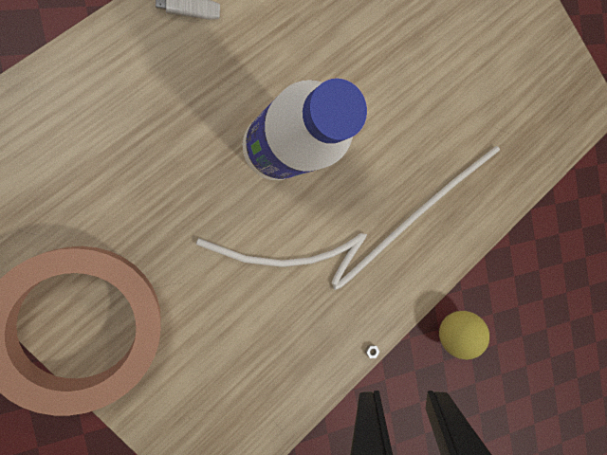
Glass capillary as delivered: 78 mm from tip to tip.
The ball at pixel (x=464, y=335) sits 364 mm from the camera.
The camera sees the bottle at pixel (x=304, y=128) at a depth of 236 mm.
